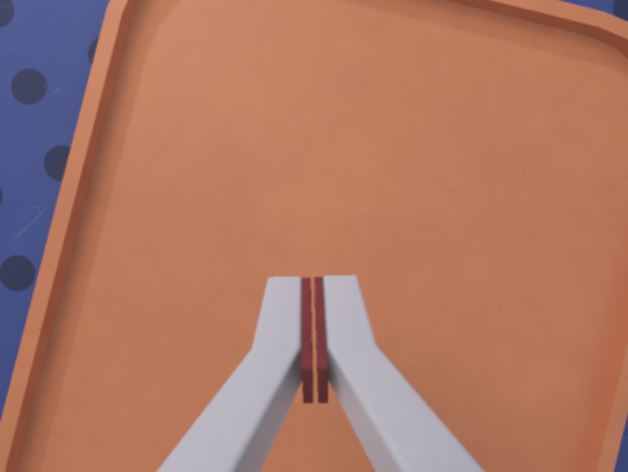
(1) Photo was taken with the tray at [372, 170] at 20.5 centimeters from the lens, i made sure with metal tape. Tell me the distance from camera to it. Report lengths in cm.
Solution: 20.5 centimeters
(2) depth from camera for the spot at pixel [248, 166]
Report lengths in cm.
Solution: roughly 20.4 centimeters
